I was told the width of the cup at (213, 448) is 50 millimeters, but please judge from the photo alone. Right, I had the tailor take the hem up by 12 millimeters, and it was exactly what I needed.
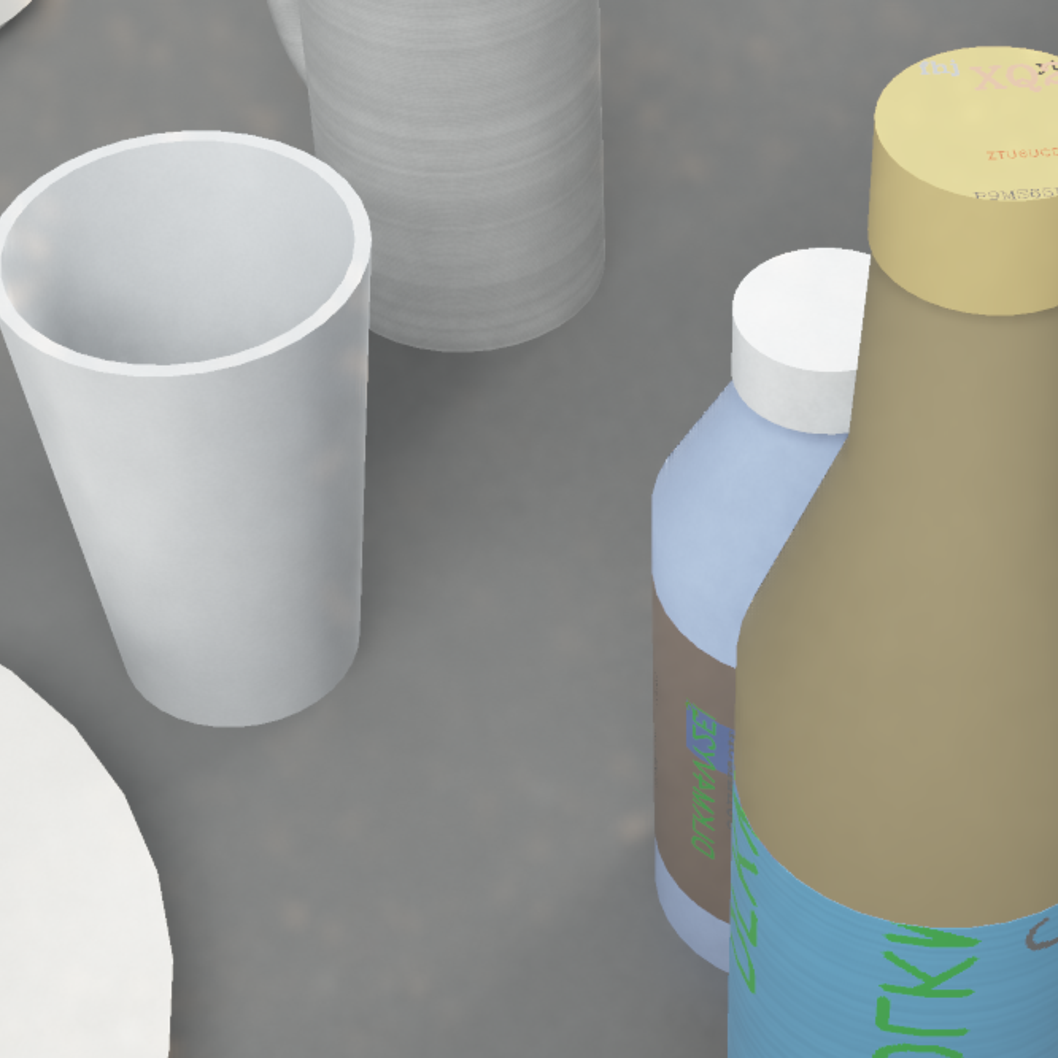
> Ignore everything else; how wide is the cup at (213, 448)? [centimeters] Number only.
6.1
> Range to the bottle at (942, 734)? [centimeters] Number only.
38.3
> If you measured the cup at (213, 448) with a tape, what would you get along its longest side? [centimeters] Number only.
11.6
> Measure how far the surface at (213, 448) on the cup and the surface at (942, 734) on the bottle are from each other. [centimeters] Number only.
18.6
